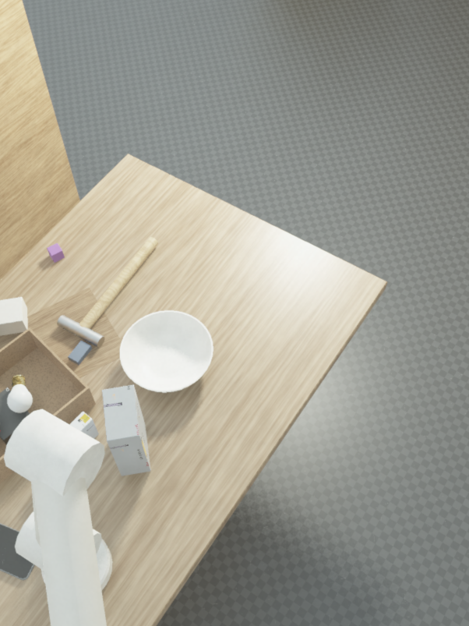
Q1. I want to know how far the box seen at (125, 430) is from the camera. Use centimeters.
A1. Around 122.7 cm

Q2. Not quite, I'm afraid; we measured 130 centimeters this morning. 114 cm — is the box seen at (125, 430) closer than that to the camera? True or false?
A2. False

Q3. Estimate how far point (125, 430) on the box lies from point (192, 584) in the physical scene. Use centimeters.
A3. Around 85.6 cm

